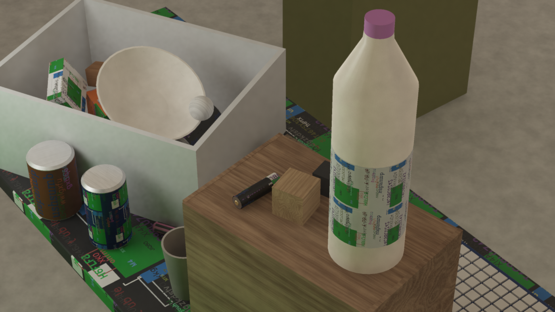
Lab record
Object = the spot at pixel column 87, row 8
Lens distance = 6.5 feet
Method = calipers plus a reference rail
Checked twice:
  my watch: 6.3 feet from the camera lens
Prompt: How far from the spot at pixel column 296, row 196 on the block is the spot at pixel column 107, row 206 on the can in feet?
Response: 1.5 feet

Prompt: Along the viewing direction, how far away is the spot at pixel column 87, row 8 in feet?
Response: 6.5 feet

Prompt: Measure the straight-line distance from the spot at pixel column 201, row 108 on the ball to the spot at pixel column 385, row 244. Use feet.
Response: 1.9 feet

